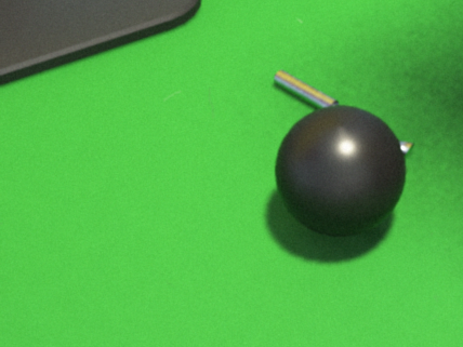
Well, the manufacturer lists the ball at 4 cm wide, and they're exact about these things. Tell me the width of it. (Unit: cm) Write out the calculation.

Physical size ≈ 4.0 cm, as given
Answer: 4.0 cm
